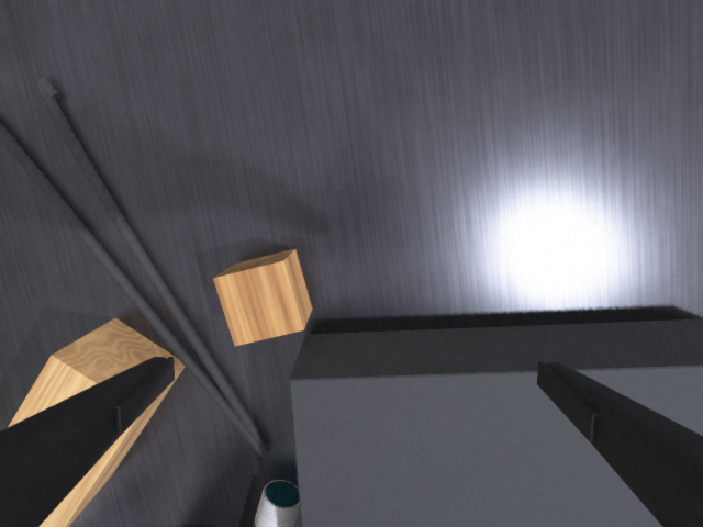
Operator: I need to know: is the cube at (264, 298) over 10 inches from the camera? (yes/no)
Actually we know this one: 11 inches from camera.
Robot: yes
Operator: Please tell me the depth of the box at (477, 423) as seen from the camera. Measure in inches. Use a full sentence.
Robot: The box at (477, 423) sits 10.2 inches from the camera.
